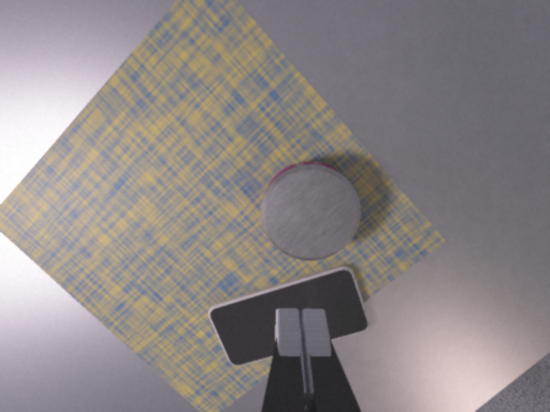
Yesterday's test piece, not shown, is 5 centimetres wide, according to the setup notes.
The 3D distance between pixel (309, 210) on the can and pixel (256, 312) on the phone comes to 13 centimetres.
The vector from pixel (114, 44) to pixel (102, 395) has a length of 37 centimetres.
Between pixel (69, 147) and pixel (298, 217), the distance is 22 centimetres.
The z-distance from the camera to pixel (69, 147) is 31 centimetres.
